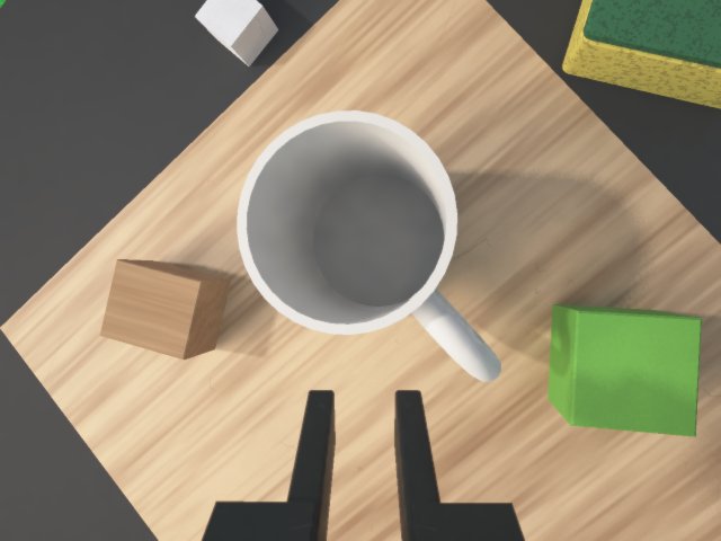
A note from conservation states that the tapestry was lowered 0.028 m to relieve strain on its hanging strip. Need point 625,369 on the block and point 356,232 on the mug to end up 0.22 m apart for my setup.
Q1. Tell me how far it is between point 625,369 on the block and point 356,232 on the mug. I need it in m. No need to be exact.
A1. 0.12 m

